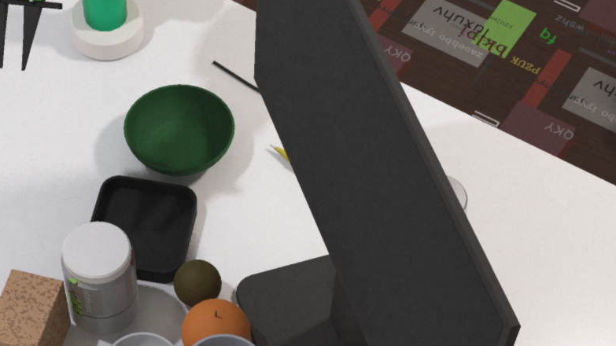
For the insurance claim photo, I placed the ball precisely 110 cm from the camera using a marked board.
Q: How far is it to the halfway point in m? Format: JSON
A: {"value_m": 0.55}
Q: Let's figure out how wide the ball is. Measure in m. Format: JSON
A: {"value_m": 0.04}
